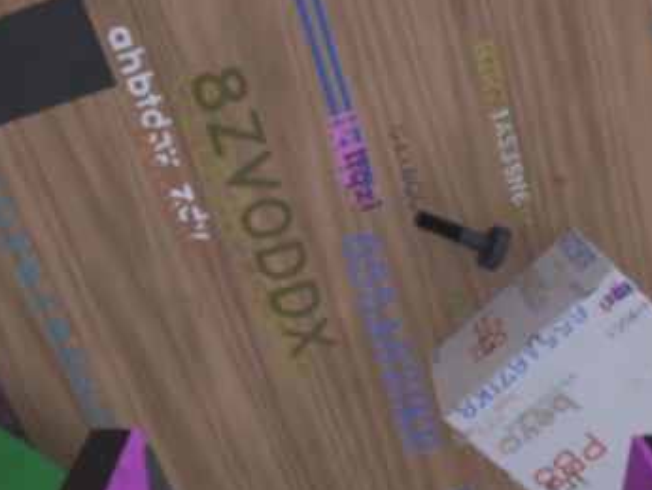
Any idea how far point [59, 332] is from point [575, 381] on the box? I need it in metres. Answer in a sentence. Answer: The 3D distance between point [575, 381] on the box and point [59, 332] comes to 0.17m.
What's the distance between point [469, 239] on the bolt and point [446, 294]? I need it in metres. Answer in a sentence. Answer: Measured in 3D, the distance from point [469, 239] on the bolt to point [446, 294] is 0.025m.
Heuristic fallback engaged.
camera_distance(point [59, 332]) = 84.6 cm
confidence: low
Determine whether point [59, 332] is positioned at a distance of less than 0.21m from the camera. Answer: no
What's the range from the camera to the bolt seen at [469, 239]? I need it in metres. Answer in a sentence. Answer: The bolt seen at [469, 239] sits 0.23m from the camera.
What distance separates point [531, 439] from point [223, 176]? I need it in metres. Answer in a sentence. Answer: A string stretched from point [531, 439] to point [223, 176] would measure 0.124m.
